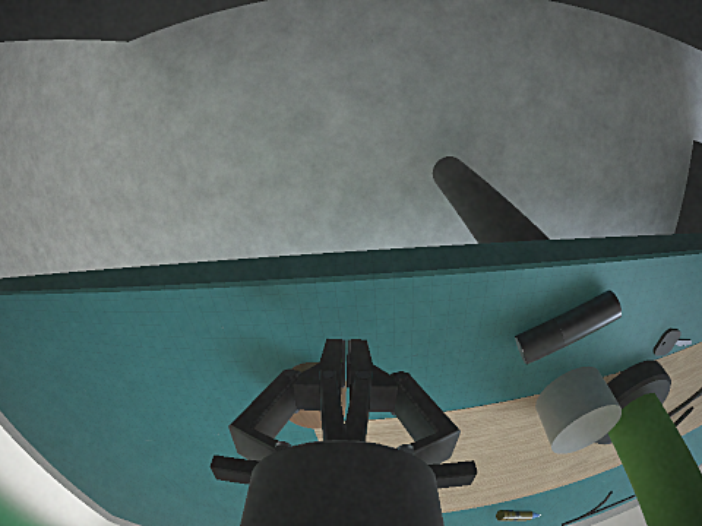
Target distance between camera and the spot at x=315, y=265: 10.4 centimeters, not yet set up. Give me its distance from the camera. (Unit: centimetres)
Approx. 17.8 centimeters

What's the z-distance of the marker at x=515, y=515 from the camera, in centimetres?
Approx. 32.6 centimeters

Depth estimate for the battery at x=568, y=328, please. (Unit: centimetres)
Approx. 16.1 centimeters

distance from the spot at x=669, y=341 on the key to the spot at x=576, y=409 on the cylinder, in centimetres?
Approx. 11.2 centimeters

